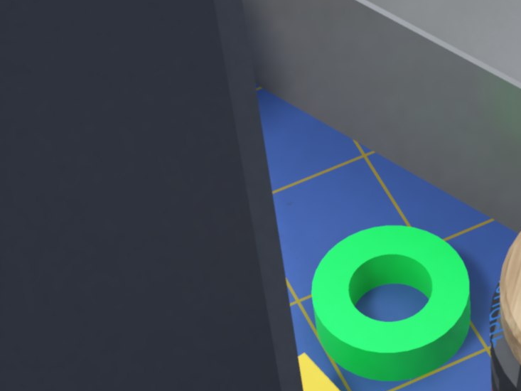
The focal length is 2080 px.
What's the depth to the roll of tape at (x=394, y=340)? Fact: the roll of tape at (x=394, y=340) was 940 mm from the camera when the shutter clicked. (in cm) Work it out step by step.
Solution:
Distance = 94.0 cm (given)
There's nothing to calculate: the depth is 94.0 cm.
